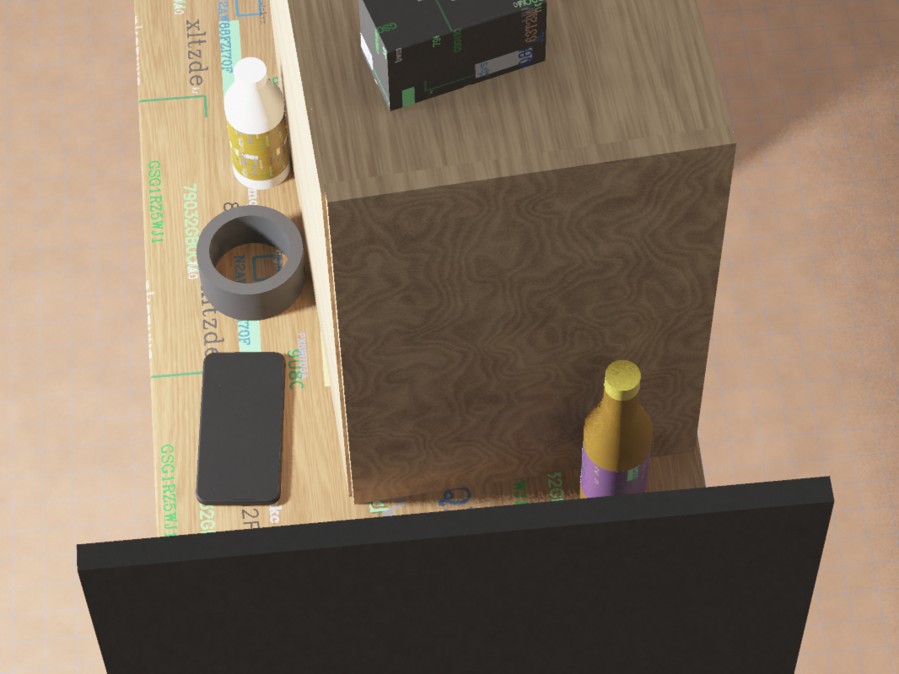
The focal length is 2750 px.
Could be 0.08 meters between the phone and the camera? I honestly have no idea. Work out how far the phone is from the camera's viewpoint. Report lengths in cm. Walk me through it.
True span ≈ 7.7 cm
Endpoints: (199, 426), (282, 430)
Apparent span = √((282 − 199)² + (430 − 426)²) = 83 px
Depth = focal length × true span ÷ apparent span = 2750 × 7.7 ÷ 83 = 255.1 cm
